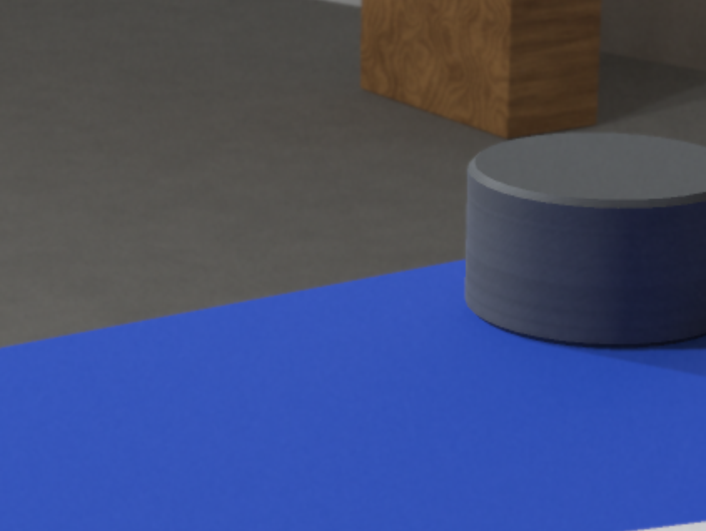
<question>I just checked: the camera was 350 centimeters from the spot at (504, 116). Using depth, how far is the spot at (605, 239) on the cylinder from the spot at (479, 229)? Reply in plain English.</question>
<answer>Straight-line distance, the spot at (605, 239) on the cylinder to the spot at (479, 229): 2.4 centimeters.</answer>
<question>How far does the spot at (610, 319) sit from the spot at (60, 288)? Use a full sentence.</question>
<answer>The spot at (60, 288) and the spot at (610, 319) are 246.7 centimeters apart.</answer>
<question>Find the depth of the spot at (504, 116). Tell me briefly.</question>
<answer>The spot at (504, 116) is at a depth of 350 centimeters.</answer>
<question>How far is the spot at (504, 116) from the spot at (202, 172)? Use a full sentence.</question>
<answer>The 3D distance between the spot at (504, 116) and the spot at (202, 172) comes to 44.5 centimeters.</answer>
